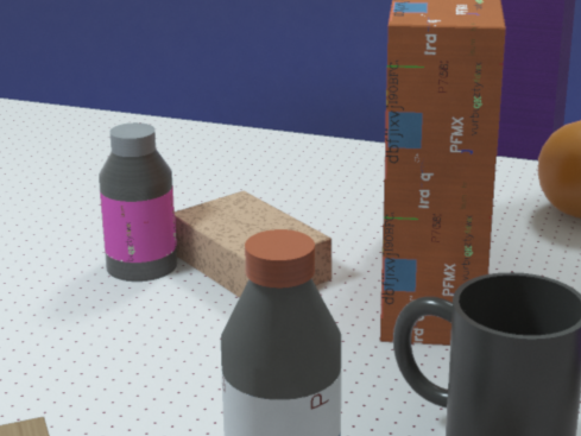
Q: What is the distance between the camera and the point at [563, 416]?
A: I'd estimate 56.1 cm.
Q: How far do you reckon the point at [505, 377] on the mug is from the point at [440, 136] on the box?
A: About 15.8 cm apart.
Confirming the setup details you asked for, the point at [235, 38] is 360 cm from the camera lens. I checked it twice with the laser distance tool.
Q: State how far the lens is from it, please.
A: That's 360 cm.
